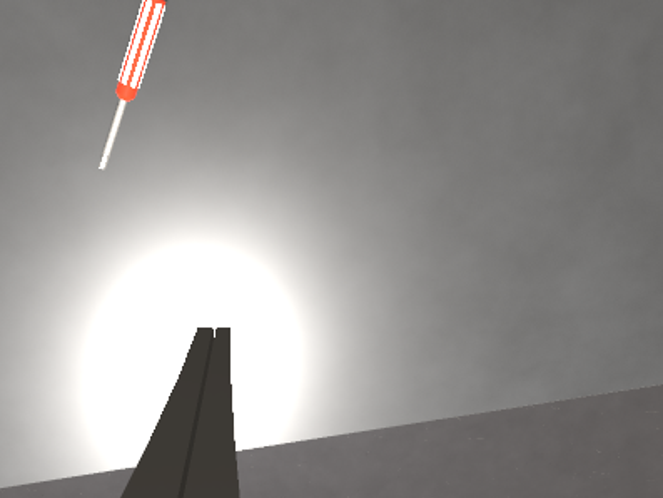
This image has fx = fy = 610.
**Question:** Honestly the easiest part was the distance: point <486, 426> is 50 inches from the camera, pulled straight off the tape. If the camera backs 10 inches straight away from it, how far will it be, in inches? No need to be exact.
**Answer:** 60 inches

